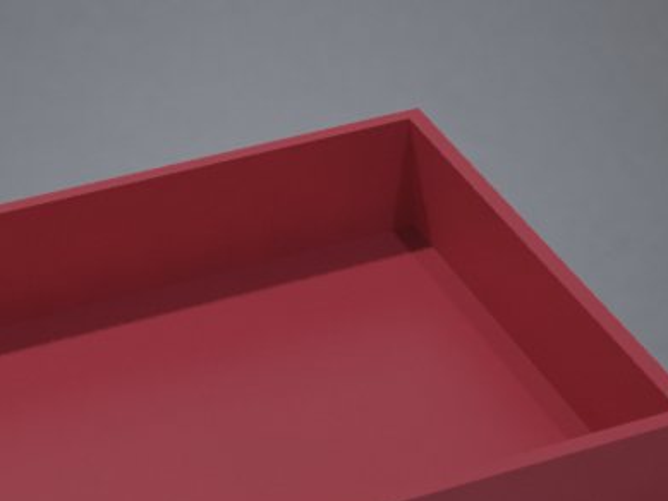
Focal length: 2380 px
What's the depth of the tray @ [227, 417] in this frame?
0.529 m
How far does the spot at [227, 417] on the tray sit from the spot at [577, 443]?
0.098 m
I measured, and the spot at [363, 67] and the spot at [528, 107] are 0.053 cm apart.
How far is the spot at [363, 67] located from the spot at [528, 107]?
I think there's been a mix-up: it looks like 0.053 m, not 0.053 cm.
